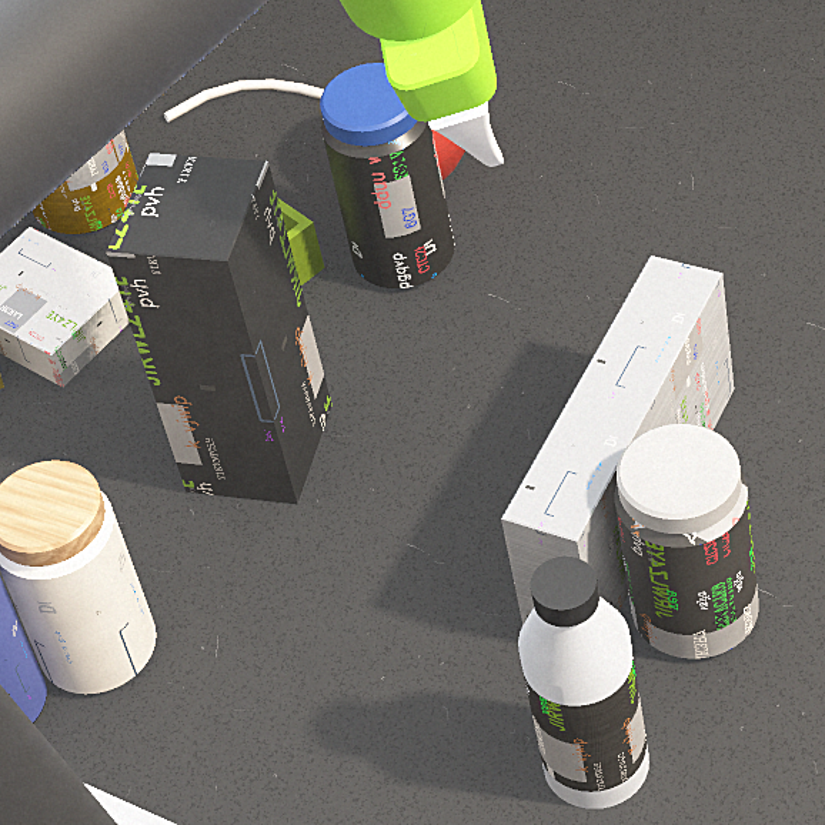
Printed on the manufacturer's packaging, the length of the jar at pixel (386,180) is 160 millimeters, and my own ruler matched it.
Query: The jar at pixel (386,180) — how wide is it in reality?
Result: roughly 69 millimeters
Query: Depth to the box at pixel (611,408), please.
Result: roughly 1514 millimeters
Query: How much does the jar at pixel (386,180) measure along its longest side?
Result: 160 millimeters
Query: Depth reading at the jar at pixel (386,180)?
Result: roughly 1688 millimeters
